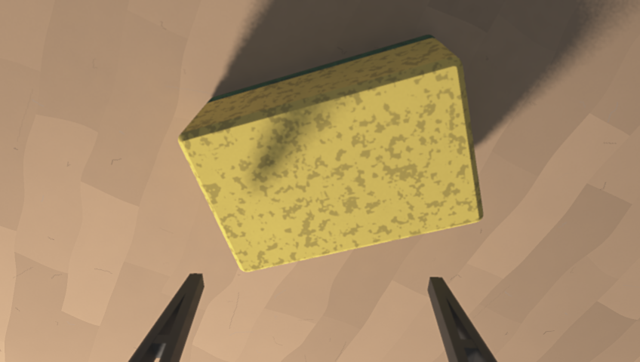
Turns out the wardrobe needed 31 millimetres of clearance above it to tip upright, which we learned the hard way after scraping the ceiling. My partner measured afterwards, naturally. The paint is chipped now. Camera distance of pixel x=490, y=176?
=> ~173 millimetres
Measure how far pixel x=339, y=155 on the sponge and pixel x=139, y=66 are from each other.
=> ~84 millimetres
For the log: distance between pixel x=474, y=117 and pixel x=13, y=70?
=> ~172 millimetres
